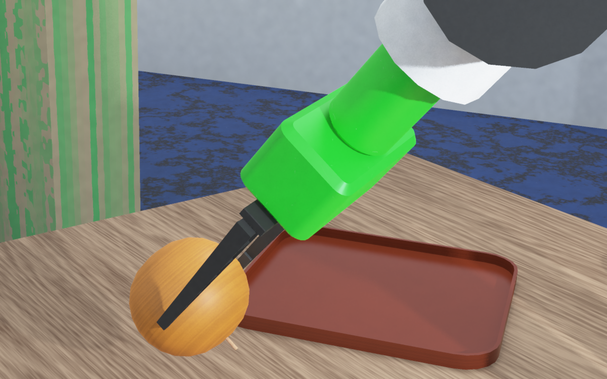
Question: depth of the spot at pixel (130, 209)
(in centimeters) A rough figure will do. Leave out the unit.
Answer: 229

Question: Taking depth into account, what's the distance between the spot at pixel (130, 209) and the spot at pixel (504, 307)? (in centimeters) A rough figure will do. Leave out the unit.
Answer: 158

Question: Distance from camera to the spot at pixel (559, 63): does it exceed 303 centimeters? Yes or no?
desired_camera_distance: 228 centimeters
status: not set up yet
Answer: Yes

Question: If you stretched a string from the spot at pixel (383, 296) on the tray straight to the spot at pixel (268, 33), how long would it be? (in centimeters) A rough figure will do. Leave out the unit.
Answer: 335

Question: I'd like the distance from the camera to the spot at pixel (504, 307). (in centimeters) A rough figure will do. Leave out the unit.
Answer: 83

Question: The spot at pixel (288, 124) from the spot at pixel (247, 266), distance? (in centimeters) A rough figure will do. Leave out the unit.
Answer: 39

